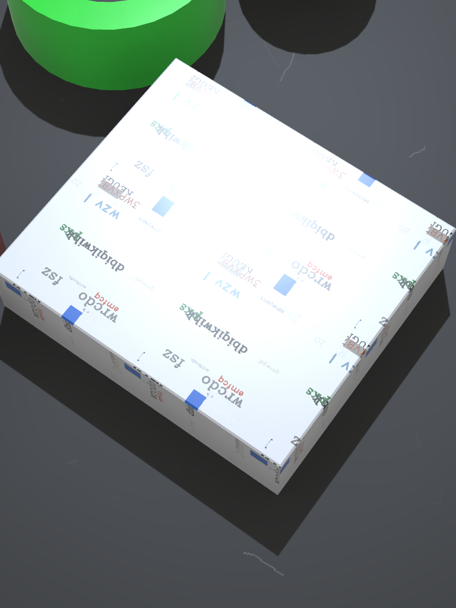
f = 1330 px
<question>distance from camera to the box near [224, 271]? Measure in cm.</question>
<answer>54.6</answer>
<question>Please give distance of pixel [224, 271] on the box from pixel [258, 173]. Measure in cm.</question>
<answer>4.8</answer>
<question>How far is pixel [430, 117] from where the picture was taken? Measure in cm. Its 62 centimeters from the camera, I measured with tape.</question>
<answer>62</answer>
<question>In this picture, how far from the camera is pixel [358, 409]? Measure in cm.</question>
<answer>56.1</answer>
